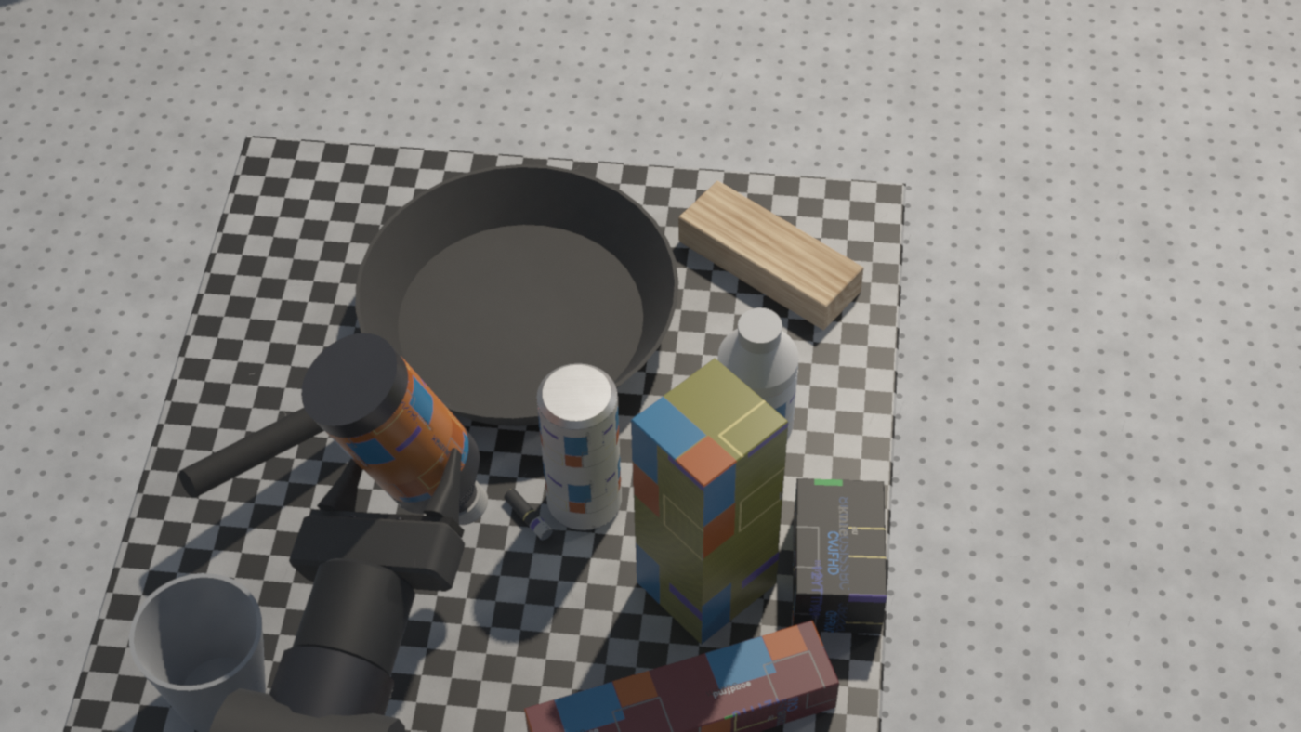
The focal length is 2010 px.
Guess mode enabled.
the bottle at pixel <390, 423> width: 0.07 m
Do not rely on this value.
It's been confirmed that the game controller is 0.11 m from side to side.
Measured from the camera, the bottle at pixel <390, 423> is 1.21 m away.
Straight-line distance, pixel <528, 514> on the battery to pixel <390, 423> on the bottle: 0.23 m.
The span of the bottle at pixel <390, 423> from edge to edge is 0.06 m.
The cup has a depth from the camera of 1.34 m.
